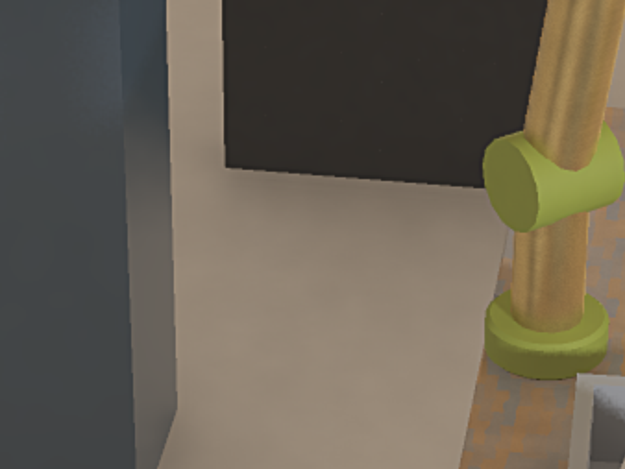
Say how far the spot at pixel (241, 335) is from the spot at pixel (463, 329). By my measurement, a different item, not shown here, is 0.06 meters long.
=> 0.3 meters.
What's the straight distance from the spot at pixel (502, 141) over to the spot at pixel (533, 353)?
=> 0.18 meters.
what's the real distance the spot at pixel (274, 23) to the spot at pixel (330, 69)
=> 0.1 meters.
